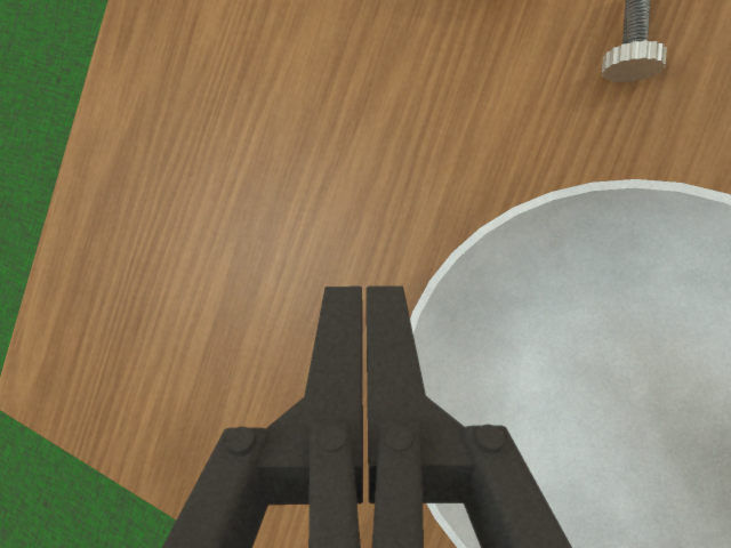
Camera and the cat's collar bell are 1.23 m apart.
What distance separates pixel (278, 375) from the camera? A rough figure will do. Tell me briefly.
The depth is 0.26 m.
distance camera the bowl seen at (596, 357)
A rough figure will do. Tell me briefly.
Close to 0.21 m.
